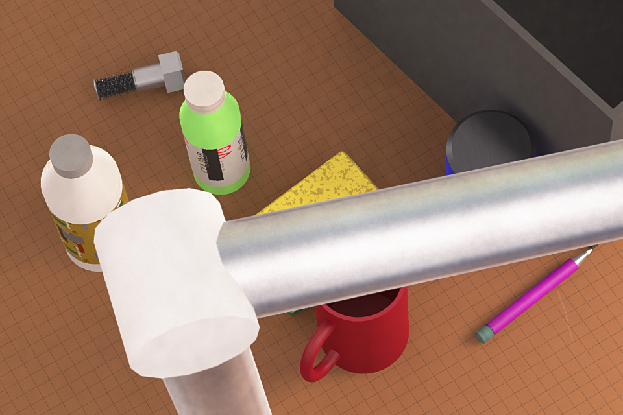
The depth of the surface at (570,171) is 93 cm.
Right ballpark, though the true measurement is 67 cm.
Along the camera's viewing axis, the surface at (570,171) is 67 cm out.
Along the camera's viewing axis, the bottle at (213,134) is 111.9 cm out.
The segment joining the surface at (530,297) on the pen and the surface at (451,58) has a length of 13.9 cm.
